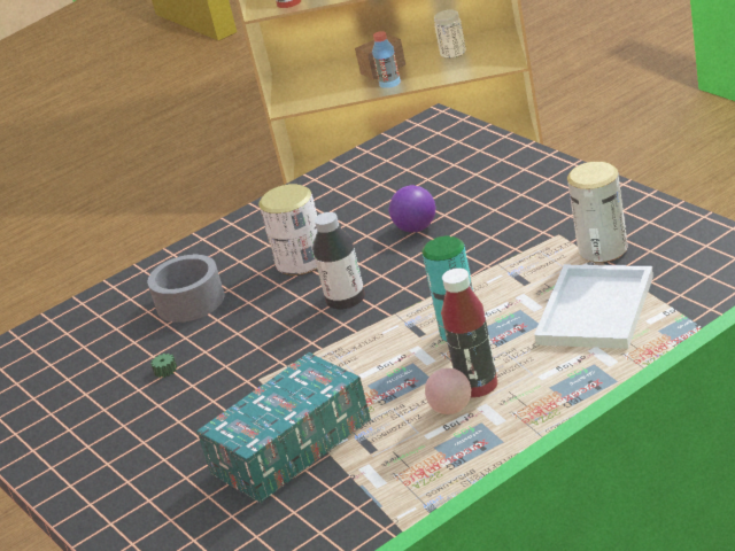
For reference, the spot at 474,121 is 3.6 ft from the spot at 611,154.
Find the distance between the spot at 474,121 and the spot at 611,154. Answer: 3.6 ft.
